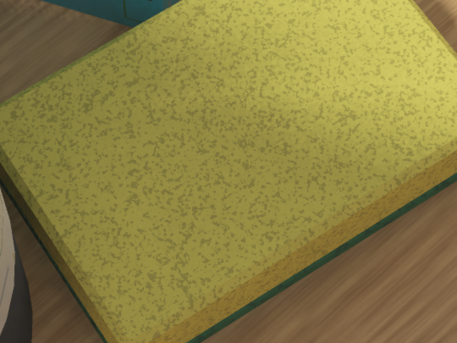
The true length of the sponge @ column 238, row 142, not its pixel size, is 11 centimetres.
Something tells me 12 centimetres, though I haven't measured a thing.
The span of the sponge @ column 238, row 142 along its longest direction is 11 centimetres.
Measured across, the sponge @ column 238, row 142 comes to 7 centimetres.
